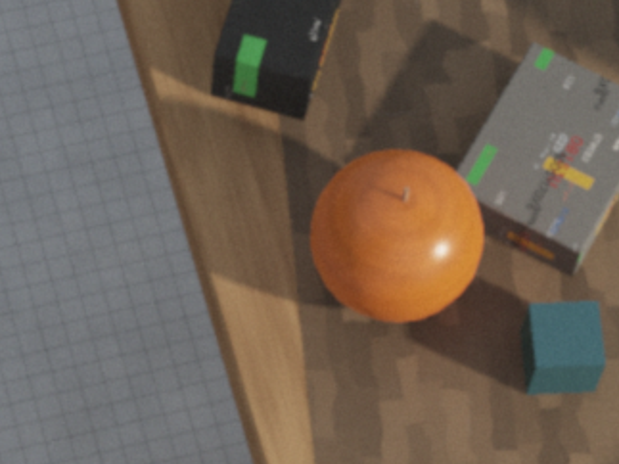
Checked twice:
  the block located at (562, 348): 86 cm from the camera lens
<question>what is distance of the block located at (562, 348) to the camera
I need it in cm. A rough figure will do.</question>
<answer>According to the information above, 86 cm.</answer>
